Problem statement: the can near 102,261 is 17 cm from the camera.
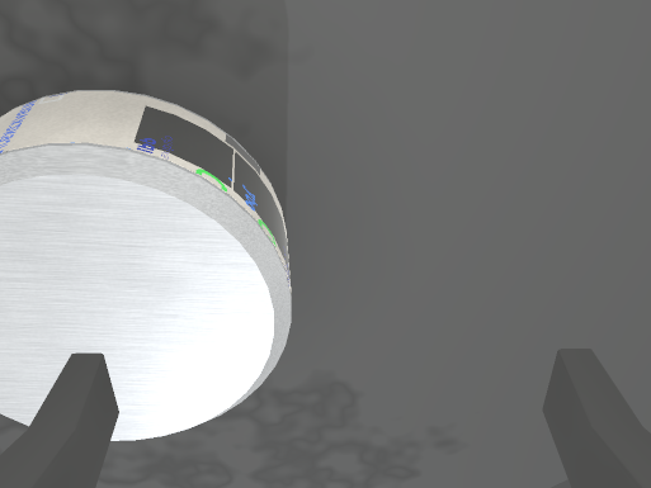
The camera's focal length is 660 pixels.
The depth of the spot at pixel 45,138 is 16 cm.
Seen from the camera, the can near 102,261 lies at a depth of 17 cm.
